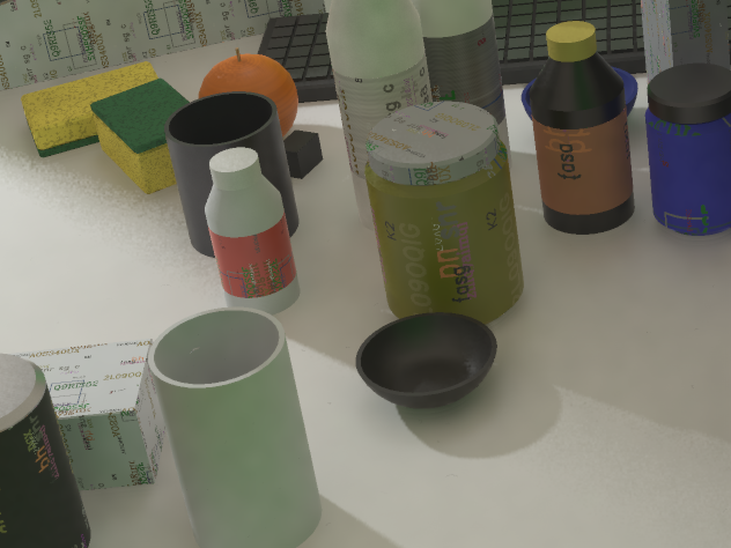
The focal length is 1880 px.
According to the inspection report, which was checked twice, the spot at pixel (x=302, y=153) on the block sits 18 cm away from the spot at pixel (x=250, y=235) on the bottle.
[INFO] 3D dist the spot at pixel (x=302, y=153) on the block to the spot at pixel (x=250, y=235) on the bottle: 18 cm
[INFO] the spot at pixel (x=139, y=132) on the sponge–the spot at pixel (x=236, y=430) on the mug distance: 44.2 cm
